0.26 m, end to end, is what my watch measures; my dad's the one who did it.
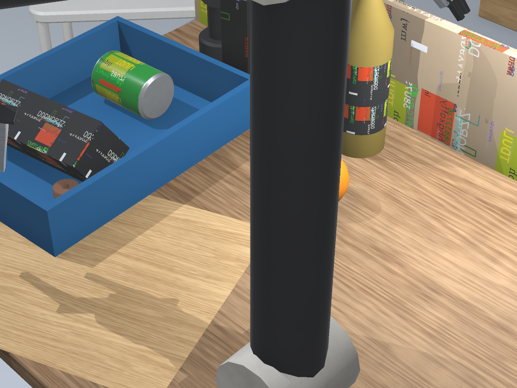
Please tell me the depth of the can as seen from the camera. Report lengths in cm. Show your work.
Physical span ≈ 12.6 cm
Endpoints: (95, 65), (170, 103)
Span in pixels = √((170 − 95)² + (103 − 65)²) = 84 px
Focal length ≈ 1010 px
Distance = focal length × physical span ÷ span in pixels = 1010 × 12.6 ÷ 84 = 151.5 cm
